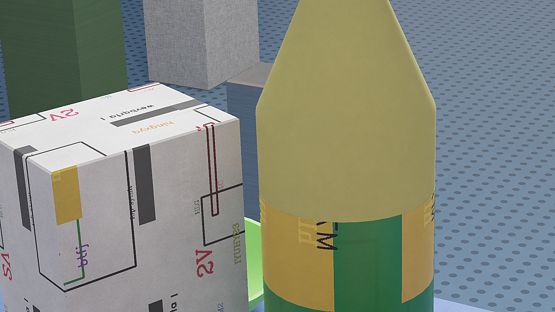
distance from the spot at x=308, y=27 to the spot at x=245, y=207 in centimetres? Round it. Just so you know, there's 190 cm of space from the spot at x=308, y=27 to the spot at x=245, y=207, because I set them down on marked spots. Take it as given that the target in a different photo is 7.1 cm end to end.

190 cm

